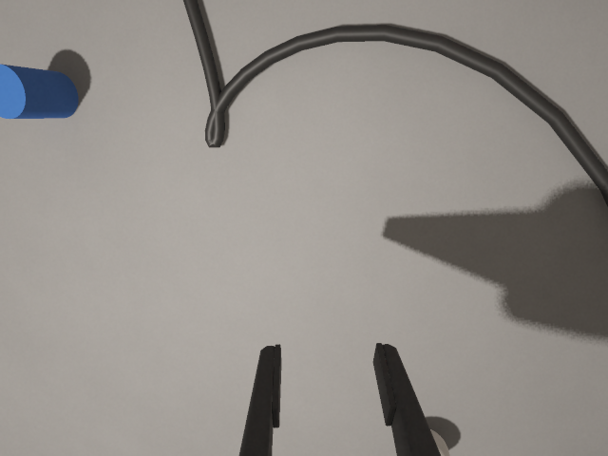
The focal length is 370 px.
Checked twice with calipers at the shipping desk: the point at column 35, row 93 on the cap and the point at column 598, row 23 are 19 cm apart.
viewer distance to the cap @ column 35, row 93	13.3 cm.
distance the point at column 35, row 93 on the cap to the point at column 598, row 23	19 cm.
